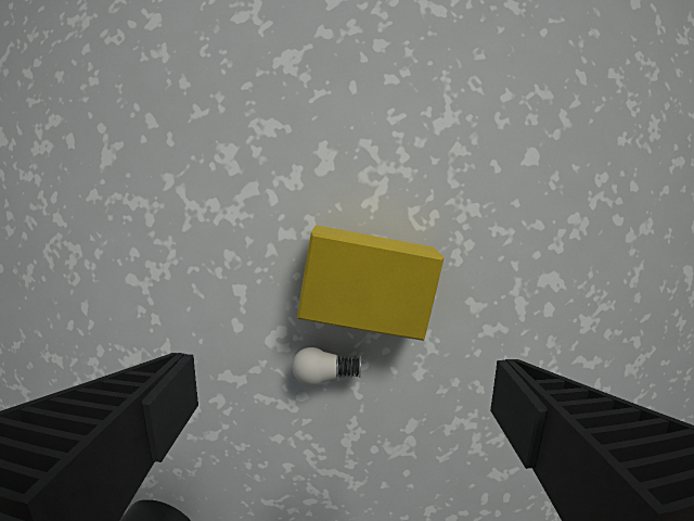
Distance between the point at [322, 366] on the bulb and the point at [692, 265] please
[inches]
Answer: 8.8in
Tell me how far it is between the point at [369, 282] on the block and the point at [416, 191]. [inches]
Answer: 2in
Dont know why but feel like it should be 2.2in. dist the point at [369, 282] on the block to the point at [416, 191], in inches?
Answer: 2in
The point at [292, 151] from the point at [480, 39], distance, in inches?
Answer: 4.2in
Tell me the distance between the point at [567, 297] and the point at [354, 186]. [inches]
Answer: 5in
